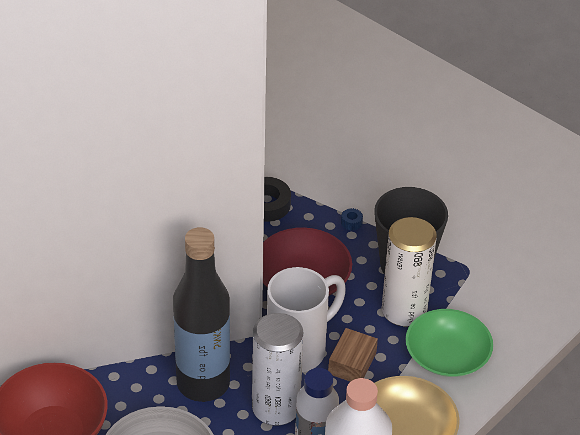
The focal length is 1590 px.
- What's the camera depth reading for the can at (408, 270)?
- 1.77 metres.
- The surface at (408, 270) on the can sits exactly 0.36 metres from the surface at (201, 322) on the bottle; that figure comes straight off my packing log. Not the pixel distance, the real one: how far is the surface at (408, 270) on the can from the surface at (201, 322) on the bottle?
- 0.36 metres.
